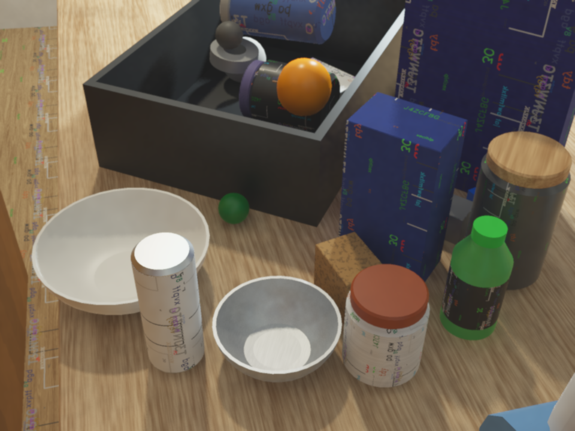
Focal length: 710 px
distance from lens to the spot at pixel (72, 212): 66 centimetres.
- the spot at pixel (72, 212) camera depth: 66 centimetres
